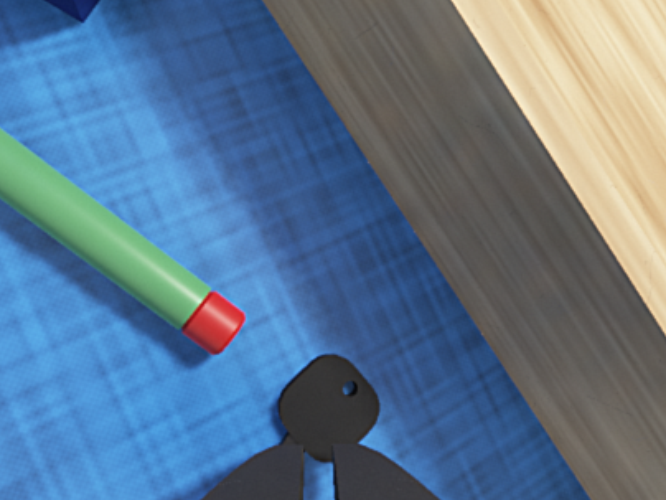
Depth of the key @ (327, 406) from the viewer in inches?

Its depth is about 4.5 in.

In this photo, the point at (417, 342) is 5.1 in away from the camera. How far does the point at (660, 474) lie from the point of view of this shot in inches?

It's 4.2 in away.

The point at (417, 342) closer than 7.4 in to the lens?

yes

